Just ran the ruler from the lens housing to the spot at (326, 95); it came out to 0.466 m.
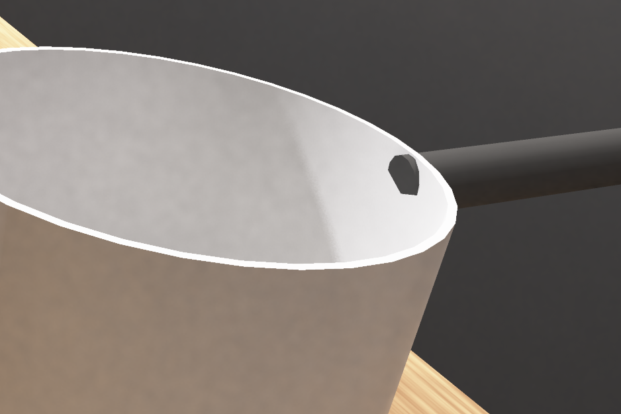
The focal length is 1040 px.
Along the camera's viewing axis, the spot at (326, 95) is 0.466 m out.
